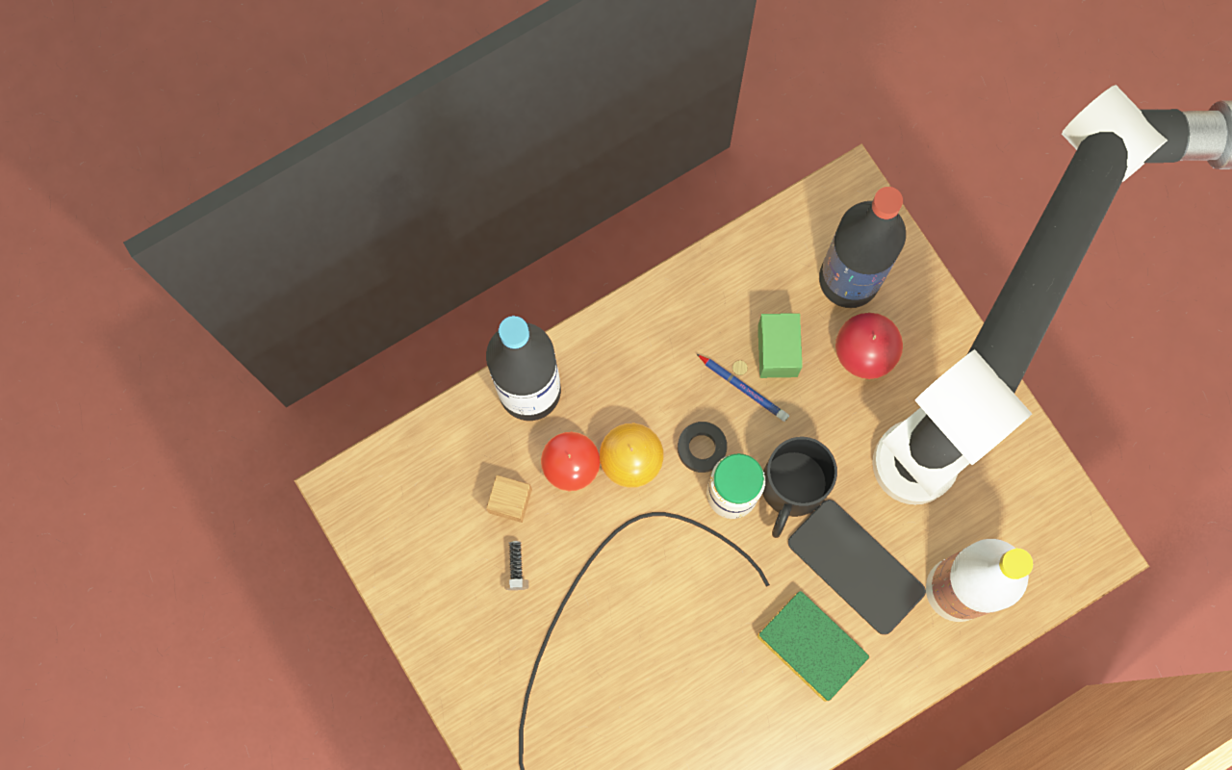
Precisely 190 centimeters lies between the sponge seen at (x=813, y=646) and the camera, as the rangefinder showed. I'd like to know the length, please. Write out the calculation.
Depth ~ 190.0 cm (from the question)
Edge pixels: (778, 613), (848, 679)
Size in pixels = sqrt((848 - 778)**2 + (679 - 613)**2) = 96 px
Focal length ~ 1640 px
Physical size = depth * size in pixels / focal length = 190.0 * 96 / 1640 = 11.1 cm
